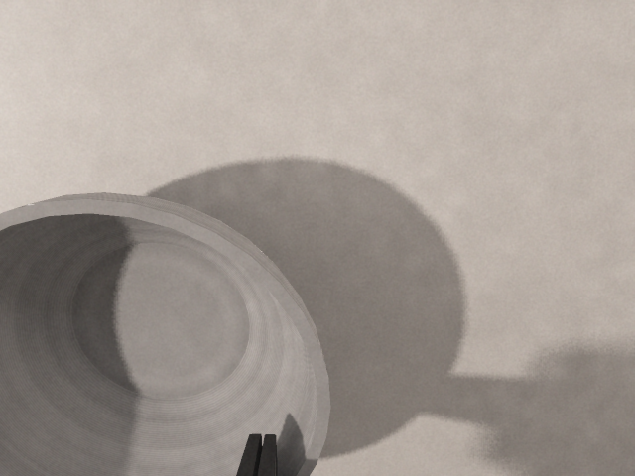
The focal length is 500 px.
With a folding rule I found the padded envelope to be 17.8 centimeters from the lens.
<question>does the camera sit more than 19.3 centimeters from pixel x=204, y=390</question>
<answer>No.</answer>
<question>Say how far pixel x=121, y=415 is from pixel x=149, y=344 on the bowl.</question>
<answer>Roughly 2.5 centimeters.</answer>
